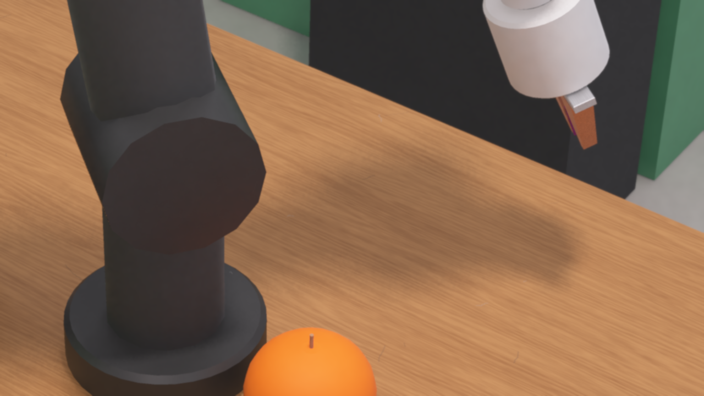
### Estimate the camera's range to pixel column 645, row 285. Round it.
approximately 156 centimeters

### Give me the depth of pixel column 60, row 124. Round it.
approximately 169 centimeters

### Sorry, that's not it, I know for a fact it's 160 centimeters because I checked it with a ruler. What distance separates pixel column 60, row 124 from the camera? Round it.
160 centimeters

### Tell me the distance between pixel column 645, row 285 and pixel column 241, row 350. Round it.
approximately 29 centimeters

